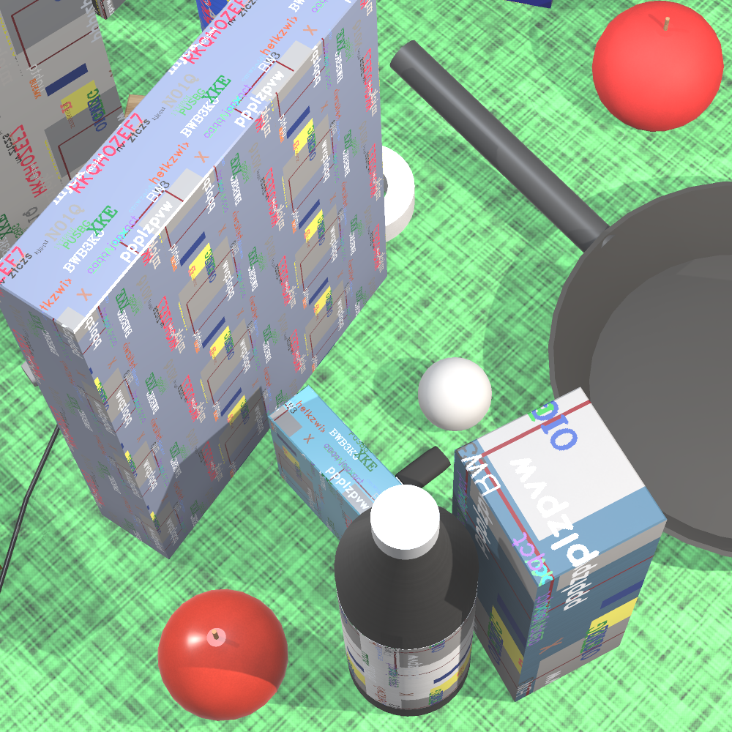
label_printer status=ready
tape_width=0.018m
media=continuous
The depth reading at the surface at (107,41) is 1.087m.
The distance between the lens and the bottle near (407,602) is 0.733m.
